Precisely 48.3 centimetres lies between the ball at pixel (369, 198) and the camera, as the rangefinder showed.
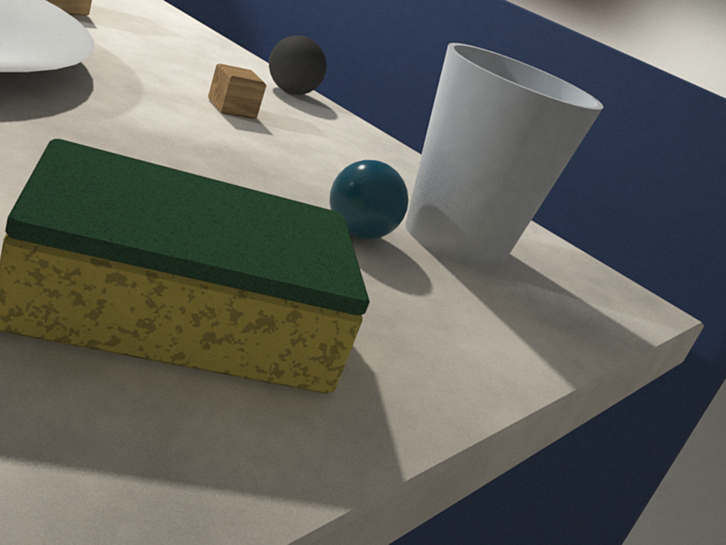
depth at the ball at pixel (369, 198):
48.3 centimetres.
